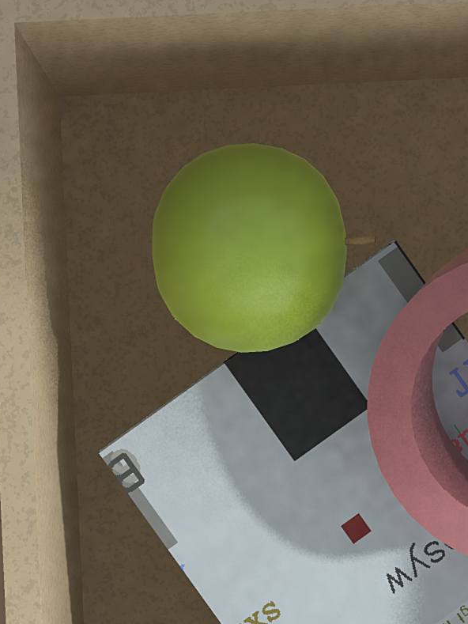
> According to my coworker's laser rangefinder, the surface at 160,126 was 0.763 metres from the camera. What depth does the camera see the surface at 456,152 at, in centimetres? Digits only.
76.3
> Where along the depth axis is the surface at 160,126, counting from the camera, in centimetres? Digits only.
76.3
